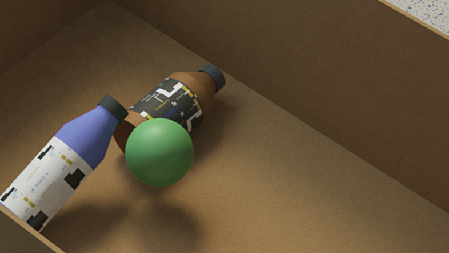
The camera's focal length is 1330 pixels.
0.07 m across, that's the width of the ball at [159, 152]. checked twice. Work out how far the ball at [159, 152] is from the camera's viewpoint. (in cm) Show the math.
Actual span ~ 7.0 cm, as given
Endpoints: (125, 152), (193, 152)
Apparent span = 193 - 125 = 68 px
Distance from the camera = focal length * actual span / apparent span = 1330 * 7.0 / 68 = 136.9 cm
